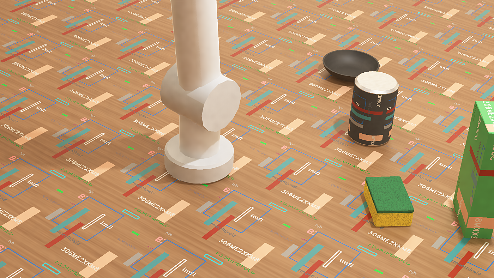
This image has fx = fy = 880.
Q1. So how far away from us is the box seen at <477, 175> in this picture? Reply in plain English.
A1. It's roughly 1.25m from the lens.

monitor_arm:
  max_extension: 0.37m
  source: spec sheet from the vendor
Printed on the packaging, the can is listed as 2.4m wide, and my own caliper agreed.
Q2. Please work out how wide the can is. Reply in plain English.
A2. 2.4m can't be right. It looks like about 0.07m.

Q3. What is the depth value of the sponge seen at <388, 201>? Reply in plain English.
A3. I'd say 1.31m.

